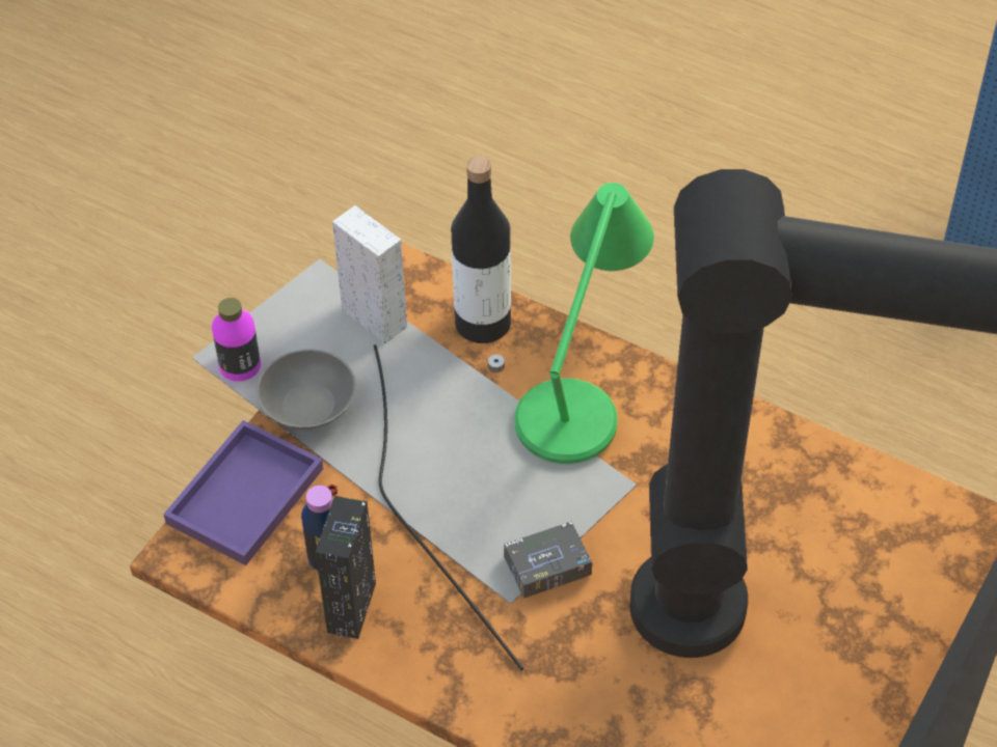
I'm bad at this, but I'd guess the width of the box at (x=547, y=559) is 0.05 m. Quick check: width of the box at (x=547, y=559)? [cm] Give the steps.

Distance from the camera ≈ 242.4 cm
Opposite edges: (511, 571), (584, 546)
Apparent size = sqrt((584 - 511)^2 + (571 - 546)^2) = 77 px
Focal length ≈ 2000 px
True size = distance from the camera * apparent size / focal length = 242.4 * 77 / 2000 = 9.3 cm
